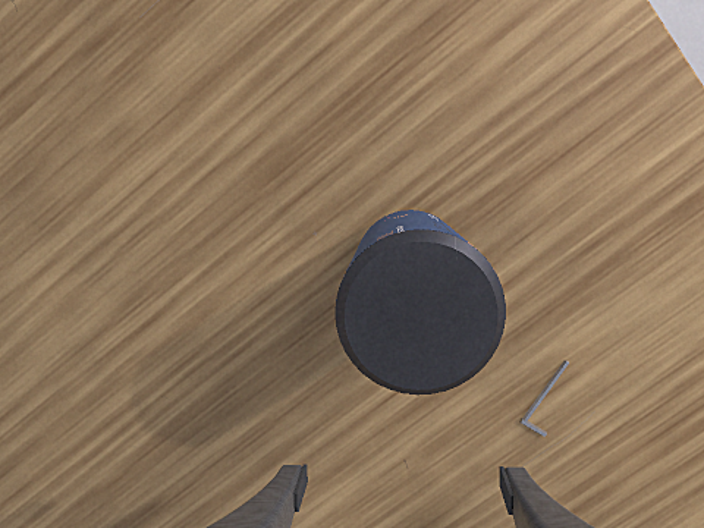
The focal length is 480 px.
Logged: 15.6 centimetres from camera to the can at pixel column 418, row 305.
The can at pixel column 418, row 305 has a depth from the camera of 15.6 centimetres.
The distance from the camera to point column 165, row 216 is 26.7 centimetres.
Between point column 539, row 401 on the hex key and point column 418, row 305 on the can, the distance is 15.1 centimetres.
